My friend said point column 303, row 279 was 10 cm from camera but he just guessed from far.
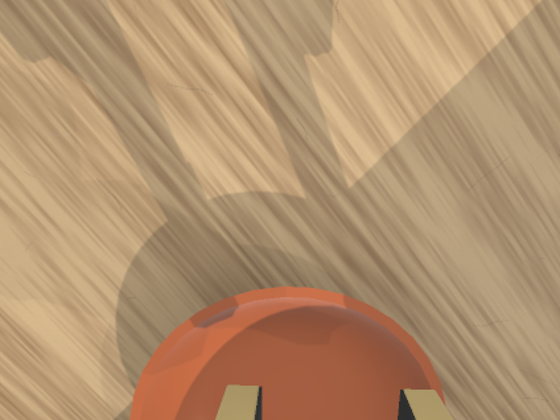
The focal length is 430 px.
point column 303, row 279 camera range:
13.5 cm
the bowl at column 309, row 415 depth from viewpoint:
13.7 cm
